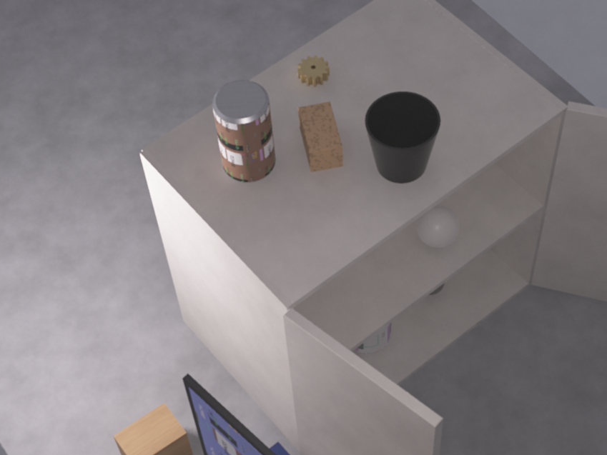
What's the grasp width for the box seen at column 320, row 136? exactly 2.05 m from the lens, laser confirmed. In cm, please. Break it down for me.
Distance from the camera = 205.0 cm (from the question)
Edge pixels: (303, 140), (337, 132)
Span in pixels = √((337 - 303)² + (140 - 132)²) = 35 px
Focal length ≈ 1240 px
Physical span = distance from the camera · span in pixels / focal length = 205.0 · 35 / 1240 = 5.8 cm
